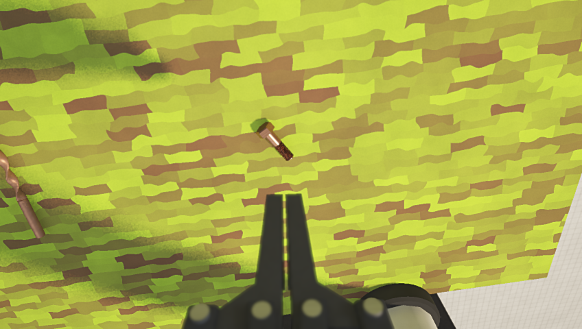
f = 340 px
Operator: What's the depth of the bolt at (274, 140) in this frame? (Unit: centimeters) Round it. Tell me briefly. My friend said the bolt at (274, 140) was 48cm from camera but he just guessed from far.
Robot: Estimated at 25cm.
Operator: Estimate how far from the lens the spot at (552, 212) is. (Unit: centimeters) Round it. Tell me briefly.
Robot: 31cm.
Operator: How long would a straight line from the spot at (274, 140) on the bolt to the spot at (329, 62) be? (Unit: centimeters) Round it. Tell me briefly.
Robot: ~7cm
